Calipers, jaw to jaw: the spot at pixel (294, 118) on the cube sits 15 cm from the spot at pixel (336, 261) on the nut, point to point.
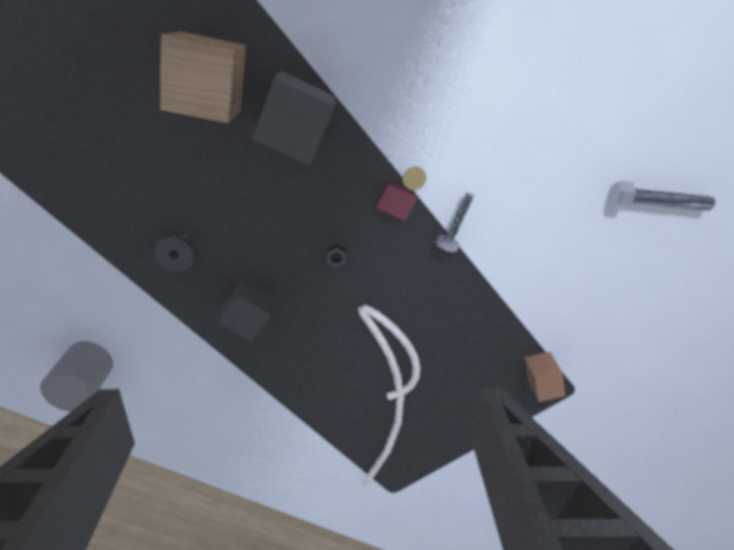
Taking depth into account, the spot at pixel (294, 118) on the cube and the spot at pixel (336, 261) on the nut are 15 cm apart.
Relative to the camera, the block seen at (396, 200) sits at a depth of 45.4 cm.
